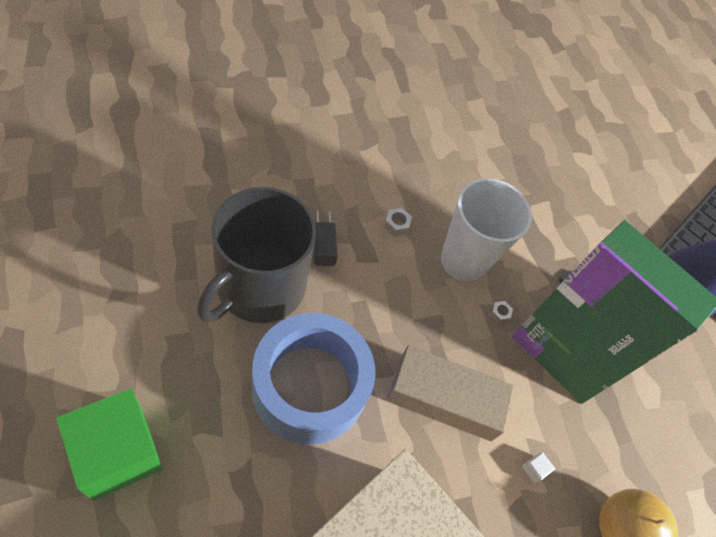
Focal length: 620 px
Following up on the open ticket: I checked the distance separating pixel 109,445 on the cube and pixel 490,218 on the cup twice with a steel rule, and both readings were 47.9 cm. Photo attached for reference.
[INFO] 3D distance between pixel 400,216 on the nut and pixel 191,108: 31.6 cm
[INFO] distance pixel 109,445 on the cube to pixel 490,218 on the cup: 47.9 cm
